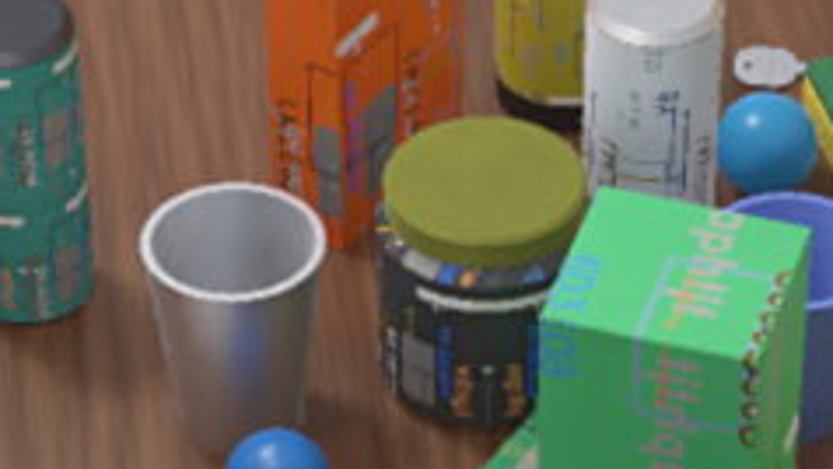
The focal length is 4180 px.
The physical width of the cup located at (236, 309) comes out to 6 centimeters.
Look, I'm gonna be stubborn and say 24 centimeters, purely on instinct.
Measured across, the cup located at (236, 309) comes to 6 centimeters.
